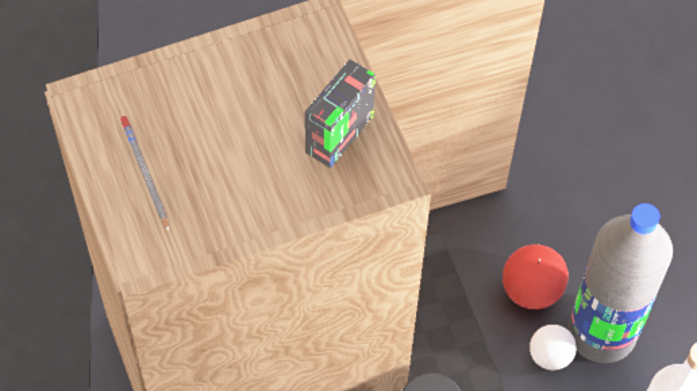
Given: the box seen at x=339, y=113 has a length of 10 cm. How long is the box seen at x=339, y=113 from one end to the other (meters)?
0.1 m
